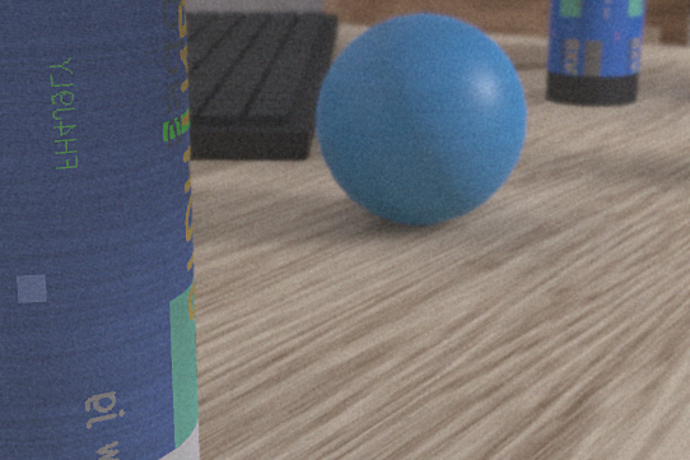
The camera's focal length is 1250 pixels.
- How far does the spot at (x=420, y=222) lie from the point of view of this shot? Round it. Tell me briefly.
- The spot at (x=420, y=222) sits 0.4 m from the camera.
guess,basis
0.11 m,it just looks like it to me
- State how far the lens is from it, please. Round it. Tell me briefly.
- Along the camera's viewing axis, the spot at (x=420, y=222) is 0.4 m out.
